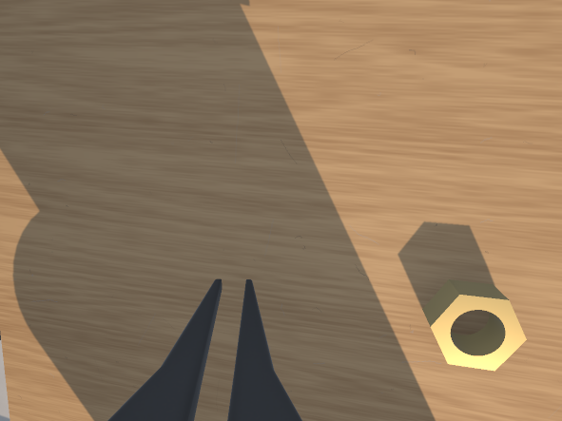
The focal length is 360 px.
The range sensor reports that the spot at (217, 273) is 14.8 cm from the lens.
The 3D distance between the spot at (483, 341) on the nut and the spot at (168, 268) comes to 12.3 cm.
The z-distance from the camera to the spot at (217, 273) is 14.8 cm.
